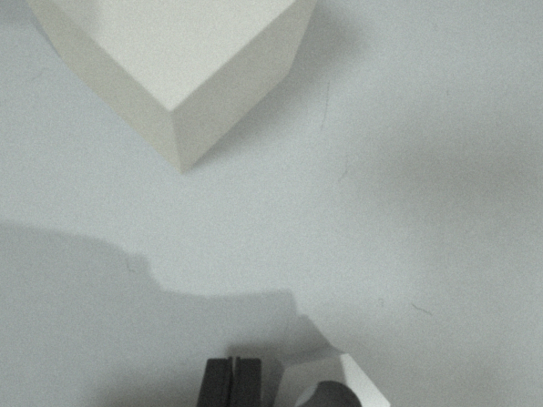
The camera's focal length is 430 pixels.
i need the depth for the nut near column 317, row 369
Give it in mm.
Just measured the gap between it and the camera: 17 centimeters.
The camera sees the nut near column 317, row 369 at a depth of 170 mm.
